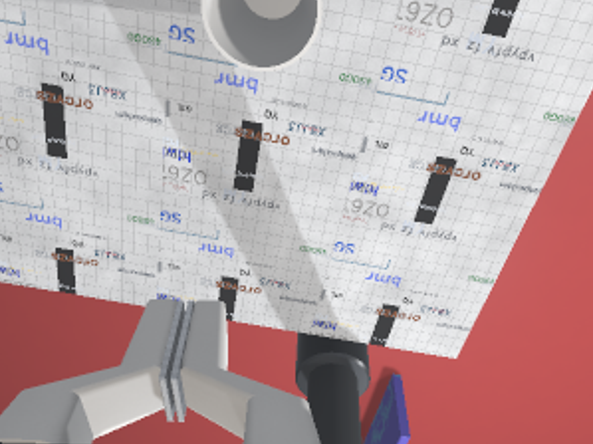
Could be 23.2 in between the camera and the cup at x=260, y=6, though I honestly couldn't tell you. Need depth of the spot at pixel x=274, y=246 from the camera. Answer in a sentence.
In camera coordinates, the spot at pixel x=274, y=246 has a depth of 22.7 in.
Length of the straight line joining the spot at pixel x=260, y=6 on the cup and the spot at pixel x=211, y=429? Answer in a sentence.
The distance from the spot at pixel x=260, y=6 on the cup to the spot at pixel x=211, y=429 is 77.3 in.
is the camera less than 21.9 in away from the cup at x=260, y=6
Yes
